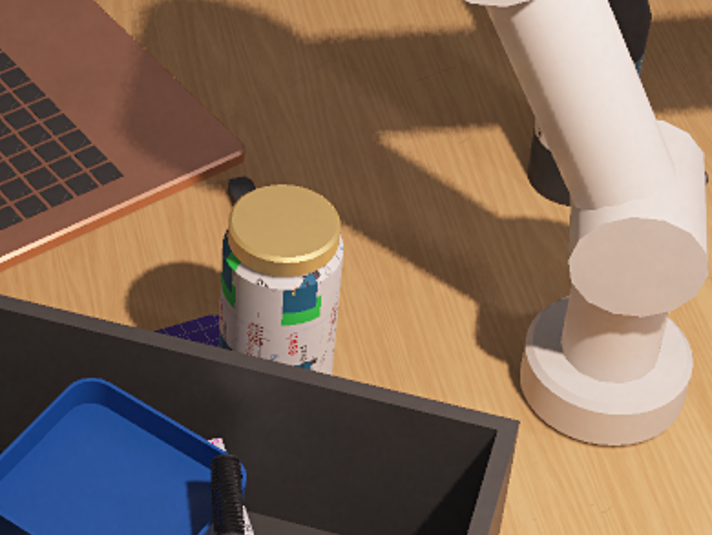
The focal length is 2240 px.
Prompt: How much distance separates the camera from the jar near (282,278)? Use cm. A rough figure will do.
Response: 123

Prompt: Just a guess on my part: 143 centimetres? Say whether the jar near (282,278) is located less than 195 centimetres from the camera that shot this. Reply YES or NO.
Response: YES

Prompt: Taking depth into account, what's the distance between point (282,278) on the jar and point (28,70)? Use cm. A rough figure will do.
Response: 36

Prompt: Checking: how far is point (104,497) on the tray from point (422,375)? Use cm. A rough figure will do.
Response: 27

